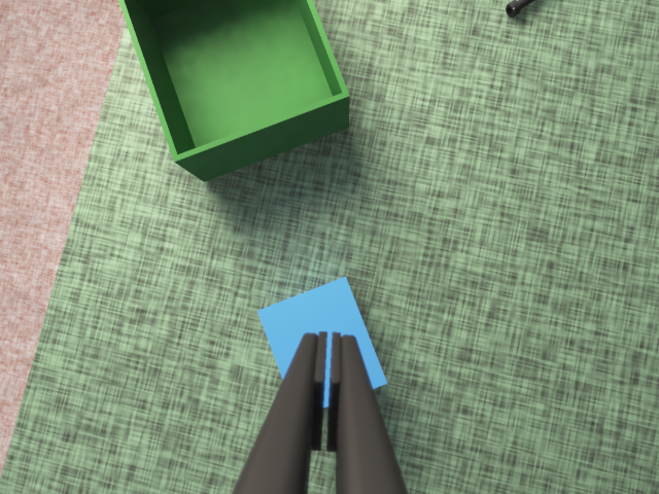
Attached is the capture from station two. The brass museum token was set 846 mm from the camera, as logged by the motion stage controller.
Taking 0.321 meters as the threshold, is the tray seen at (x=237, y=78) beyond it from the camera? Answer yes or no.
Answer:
no
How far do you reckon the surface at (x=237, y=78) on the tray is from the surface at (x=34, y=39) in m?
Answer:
1.381
